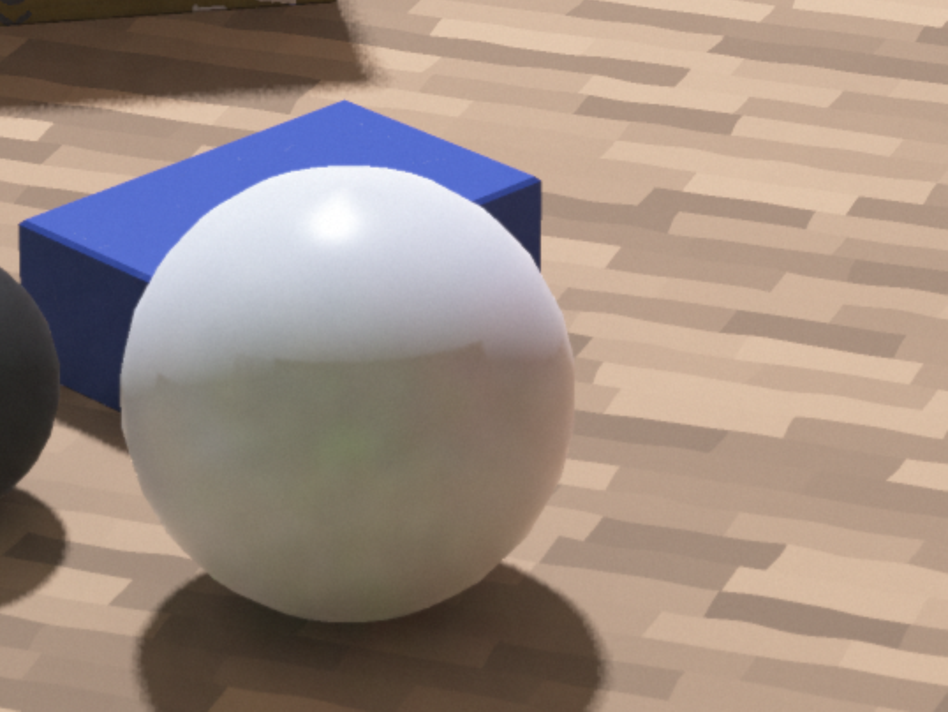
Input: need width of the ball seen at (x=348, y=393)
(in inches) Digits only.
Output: 2.6
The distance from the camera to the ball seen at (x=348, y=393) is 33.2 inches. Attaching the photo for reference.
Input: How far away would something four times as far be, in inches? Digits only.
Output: 132.8
